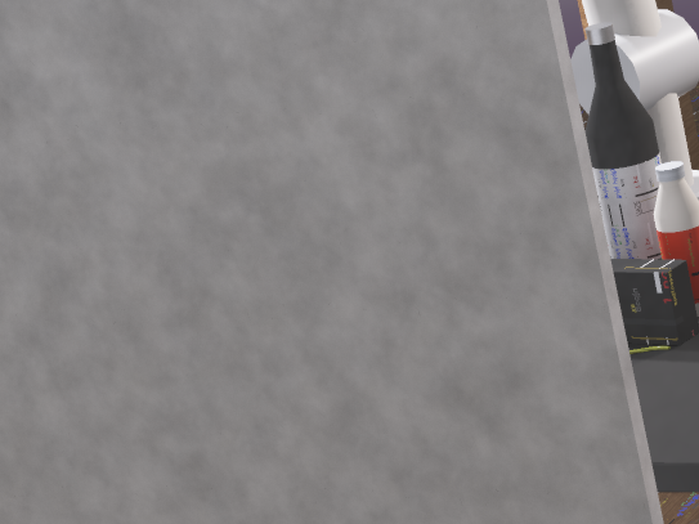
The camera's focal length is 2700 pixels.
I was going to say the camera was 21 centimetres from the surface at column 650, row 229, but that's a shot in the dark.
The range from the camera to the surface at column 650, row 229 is 296 centimetres.
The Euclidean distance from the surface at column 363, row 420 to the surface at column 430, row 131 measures 30 centimetres.
